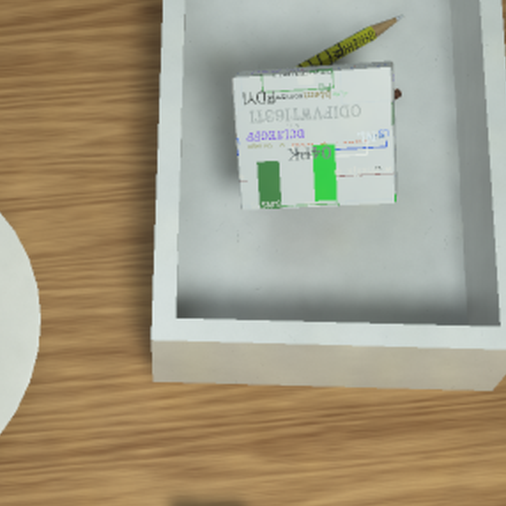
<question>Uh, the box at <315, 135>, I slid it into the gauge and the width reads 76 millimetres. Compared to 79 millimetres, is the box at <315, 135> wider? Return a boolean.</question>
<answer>false</answer>
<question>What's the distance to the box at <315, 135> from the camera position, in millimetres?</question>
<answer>609 millimetres</answer>
